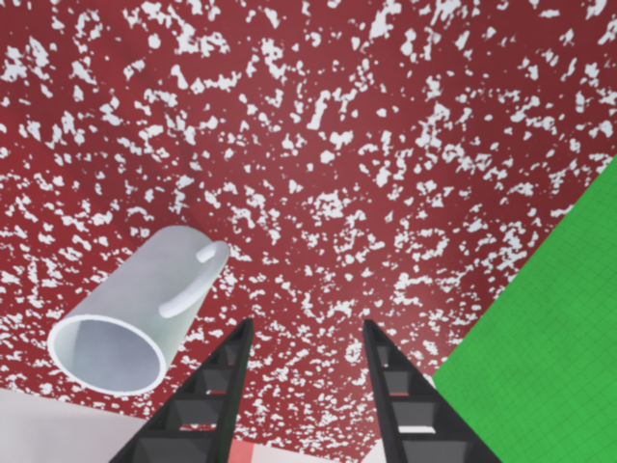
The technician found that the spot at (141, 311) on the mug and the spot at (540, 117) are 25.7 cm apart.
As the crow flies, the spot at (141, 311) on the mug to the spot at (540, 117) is 25.7 cm.
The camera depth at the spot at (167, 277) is 16.9 cm.
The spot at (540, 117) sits 18.2 cm from the camera.
